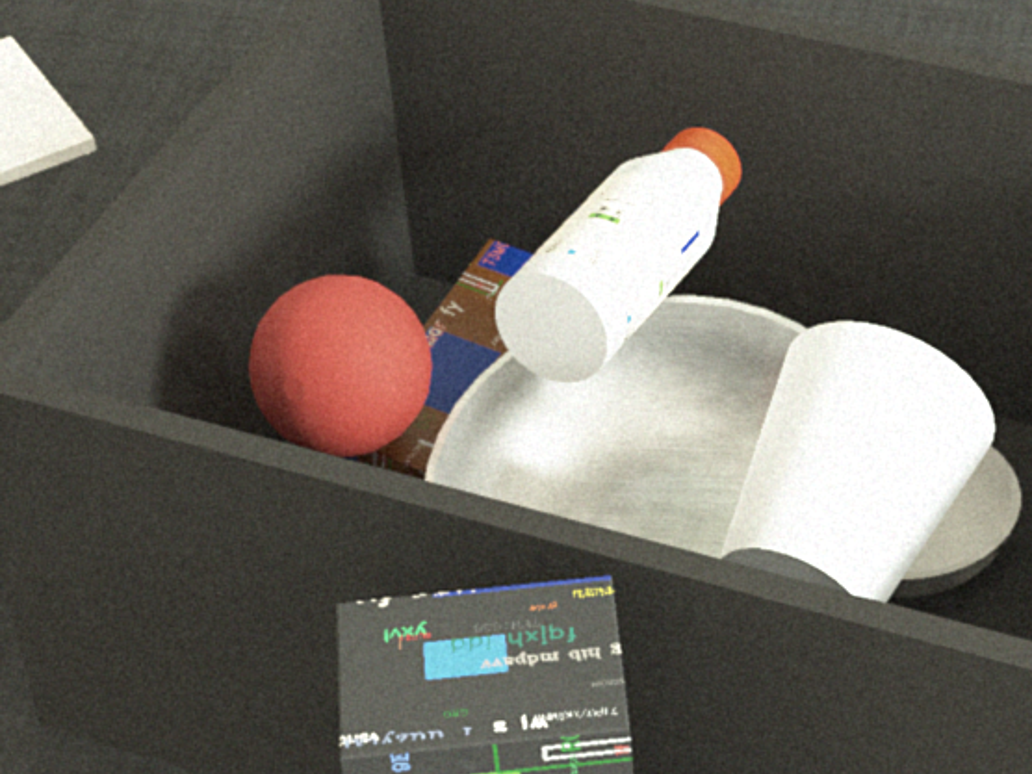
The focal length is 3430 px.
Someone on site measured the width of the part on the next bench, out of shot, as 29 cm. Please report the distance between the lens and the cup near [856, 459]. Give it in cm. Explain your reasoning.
True span ≈ 6.9 cm
Endpoints: (763, 430), (957, 494)
Apparent span = √((957 − 763)² + (494 − 430)²) = 204 px
Distance = focal length × true span / apparent span = 3430 × 6.9 / 204 = 116.0 cm
